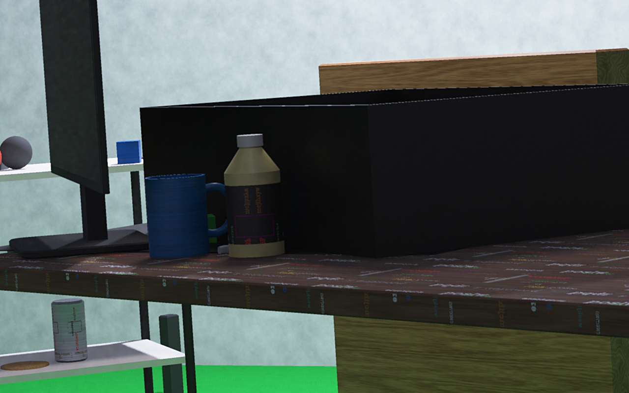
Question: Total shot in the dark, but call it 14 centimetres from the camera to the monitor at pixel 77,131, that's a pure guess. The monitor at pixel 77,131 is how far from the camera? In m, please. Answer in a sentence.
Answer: The camera is 2.59 m from the monitor at pixel 77,131.

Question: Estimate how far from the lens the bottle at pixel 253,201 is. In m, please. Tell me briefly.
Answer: Somewhere near 2.41 m.

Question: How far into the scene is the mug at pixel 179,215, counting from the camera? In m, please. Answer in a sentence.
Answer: I'd estimate 2.46 m.

